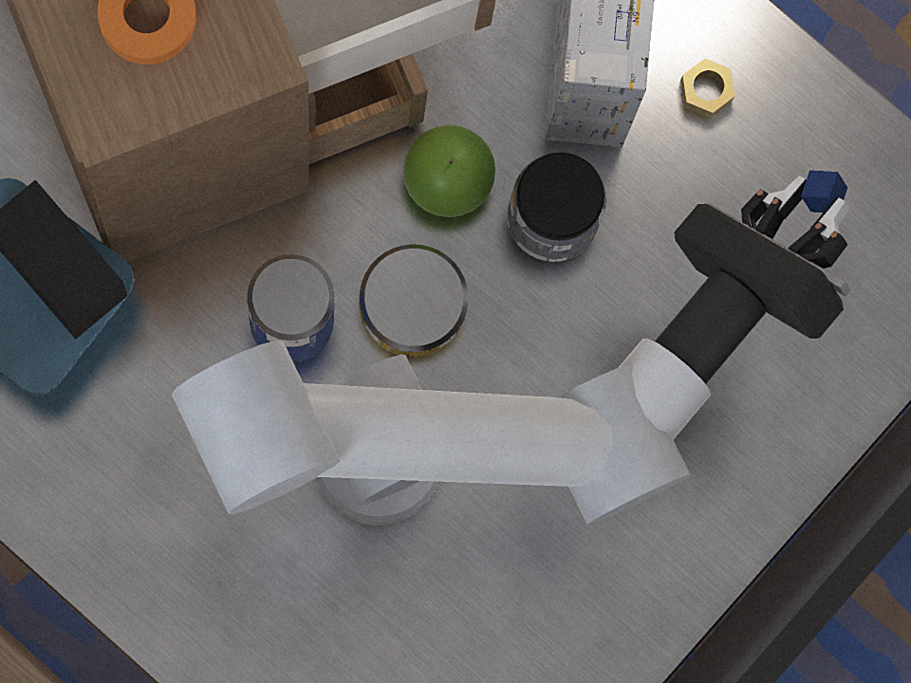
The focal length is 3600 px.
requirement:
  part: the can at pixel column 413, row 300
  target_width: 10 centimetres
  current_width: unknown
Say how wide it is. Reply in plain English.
About 8 centimetres across.
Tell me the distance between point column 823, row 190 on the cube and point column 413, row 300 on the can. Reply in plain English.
43 centimetres or so.
